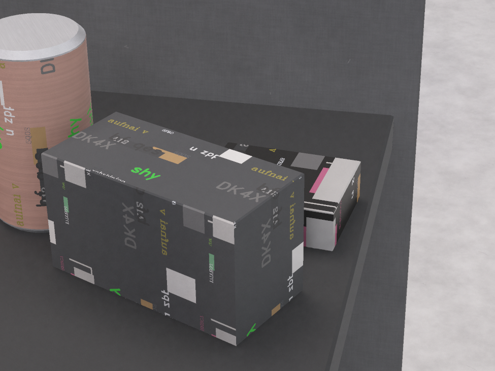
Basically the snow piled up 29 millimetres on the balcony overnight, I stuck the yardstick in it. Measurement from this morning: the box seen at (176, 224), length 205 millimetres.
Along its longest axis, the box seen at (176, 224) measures 205 millimetres.
